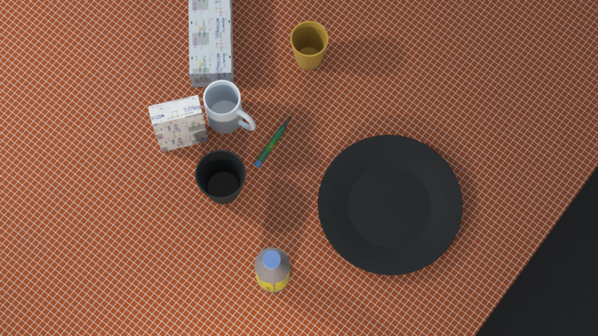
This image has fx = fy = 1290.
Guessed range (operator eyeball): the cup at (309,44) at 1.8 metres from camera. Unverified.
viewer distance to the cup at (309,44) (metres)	2.4
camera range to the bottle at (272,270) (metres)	2.16
